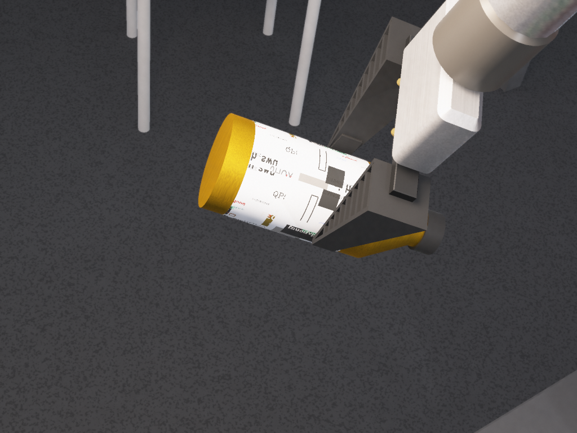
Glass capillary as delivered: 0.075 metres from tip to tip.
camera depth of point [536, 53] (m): 0.396
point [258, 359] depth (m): 1.716
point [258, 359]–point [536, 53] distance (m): 1.379
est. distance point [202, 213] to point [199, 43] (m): 0.63
